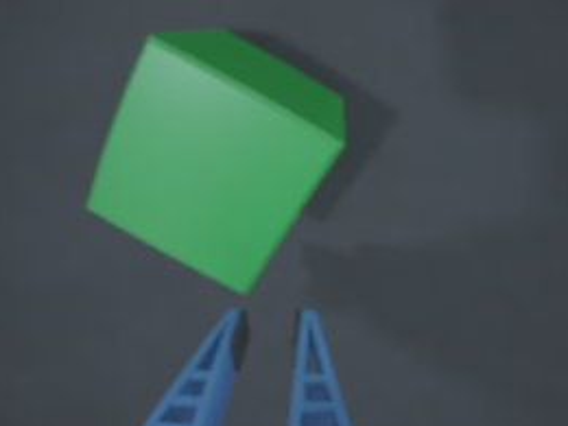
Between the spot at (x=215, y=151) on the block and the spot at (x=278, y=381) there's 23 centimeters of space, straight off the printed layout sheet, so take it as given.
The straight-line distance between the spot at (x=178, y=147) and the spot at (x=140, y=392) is 29 centimeters.
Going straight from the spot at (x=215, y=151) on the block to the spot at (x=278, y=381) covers 23 centimeters.
